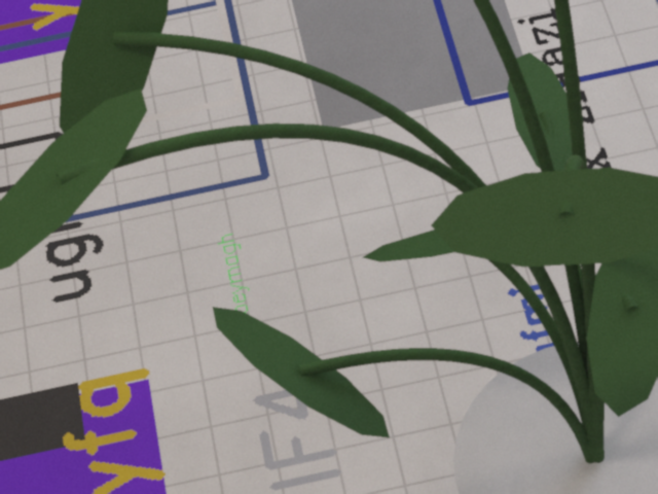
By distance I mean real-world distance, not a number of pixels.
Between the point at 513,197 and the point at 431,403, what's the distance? 34.5cm
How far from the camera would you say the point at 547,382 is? 74.9cm
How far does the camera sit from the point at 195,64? 99.4cm
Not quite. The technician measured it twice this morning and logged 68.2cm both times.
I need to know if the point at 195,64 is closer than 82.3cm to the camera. Yes
